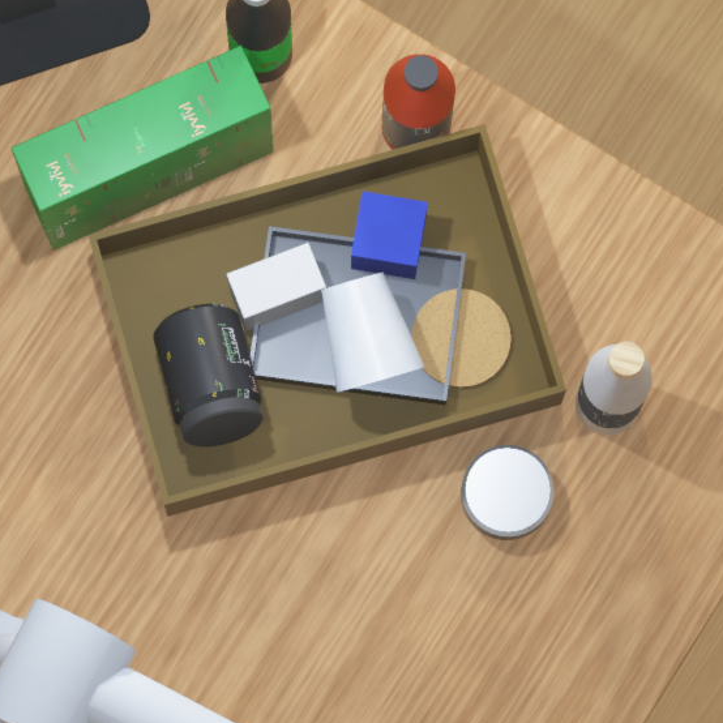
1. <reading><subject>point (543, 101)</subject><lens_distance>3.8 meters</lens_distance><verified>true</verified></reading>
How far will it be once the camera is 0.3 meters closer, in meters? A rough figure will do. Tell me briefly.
That comes to 3.5 meters.
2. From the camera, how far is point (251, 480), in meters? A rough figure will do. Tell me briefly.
The depth at point (251, 480) is 2.9 meters.
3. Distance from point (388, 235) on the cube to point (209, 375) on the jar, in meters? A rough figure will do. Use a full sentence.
Between point (209, 375) on the jar and point (388, 235) on the cube, the distance is 0.2 meters.
